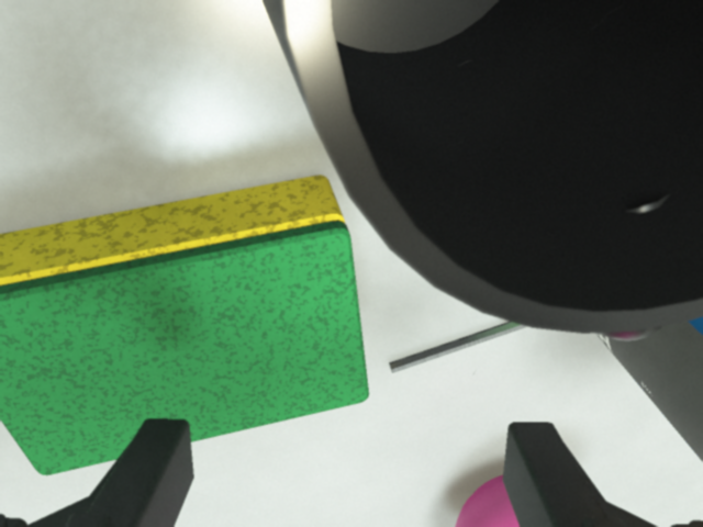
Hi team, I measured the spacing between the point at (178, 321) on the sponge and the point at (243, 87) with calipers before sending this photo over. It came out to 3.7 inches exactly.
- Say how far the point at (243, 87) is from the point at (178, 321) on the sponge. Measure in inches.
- 3.7 inches
